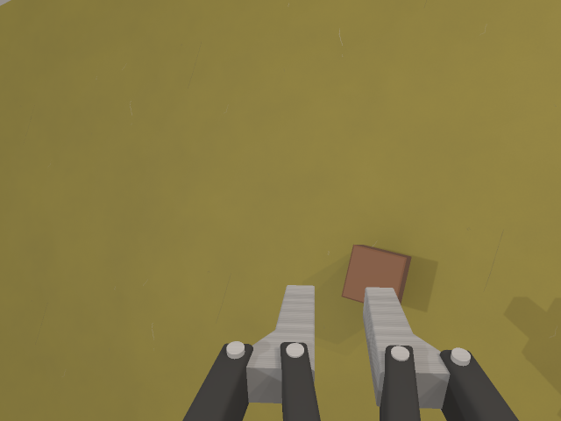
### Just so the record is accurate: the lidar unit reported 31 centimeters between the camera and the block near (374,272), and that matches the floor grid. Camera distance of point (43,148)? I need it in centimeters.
51.7

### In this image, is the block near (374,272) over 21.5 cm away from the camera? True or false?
True.

